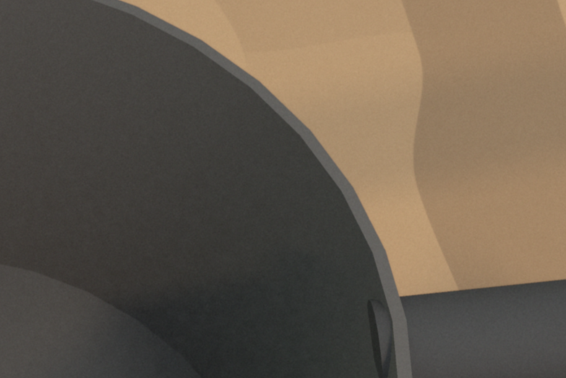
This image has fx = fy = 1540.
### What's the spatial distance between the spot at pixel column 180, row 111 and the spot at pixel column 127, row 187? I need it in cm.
approximately 3.8 cm

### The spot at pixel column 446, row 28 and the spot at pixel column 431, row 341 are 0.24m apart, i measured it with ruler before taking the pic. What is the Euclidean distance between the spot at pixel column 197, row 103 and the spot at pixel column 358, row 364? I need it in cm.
approximately 7.4 cm

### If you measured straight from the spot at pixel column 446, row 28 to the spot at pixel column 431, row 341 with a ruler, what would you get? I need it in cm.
24 cm

